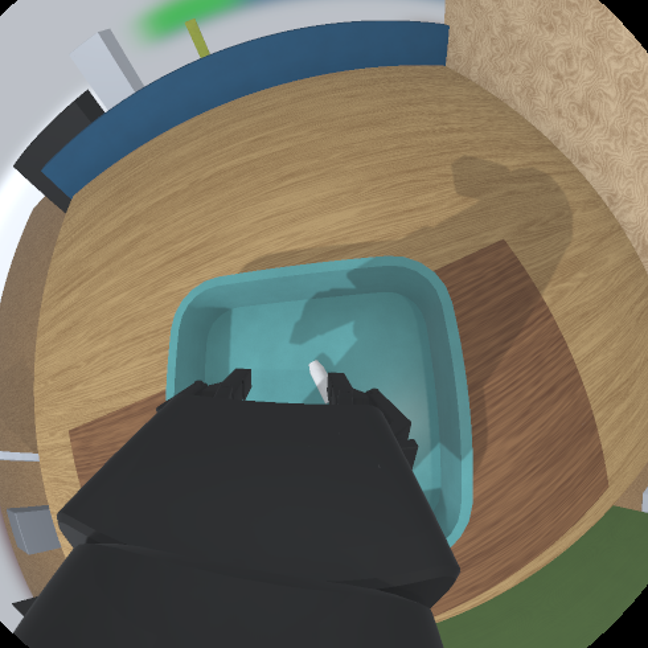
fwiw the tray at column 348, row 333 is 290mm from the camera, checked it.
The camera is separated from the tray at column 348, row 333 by 290mm.
